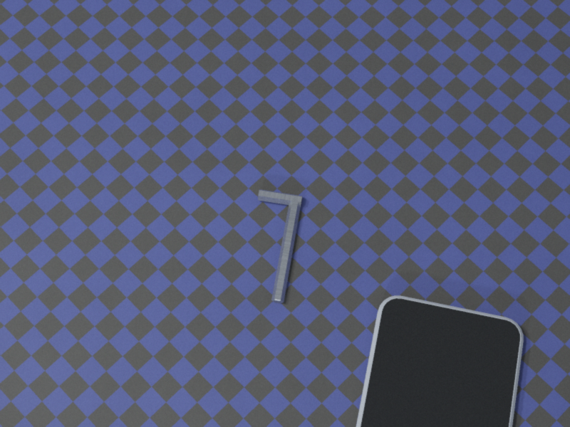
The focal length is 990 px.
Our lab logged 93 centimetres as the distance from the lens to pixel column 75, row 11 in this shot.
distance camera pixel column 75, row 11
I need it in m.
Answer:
0.93
